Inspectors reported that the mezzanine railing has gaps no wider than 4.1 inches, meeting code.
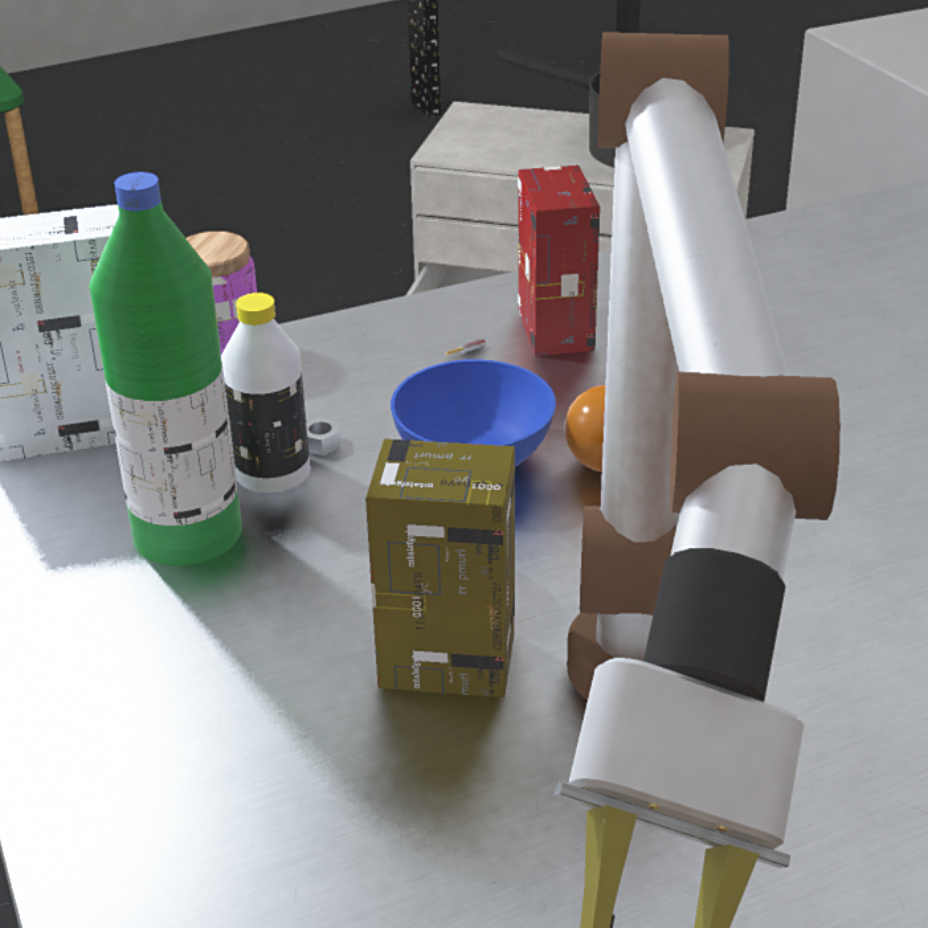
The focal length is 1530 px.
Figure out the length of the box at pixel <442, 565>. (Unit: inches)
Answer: About 7.1 inches
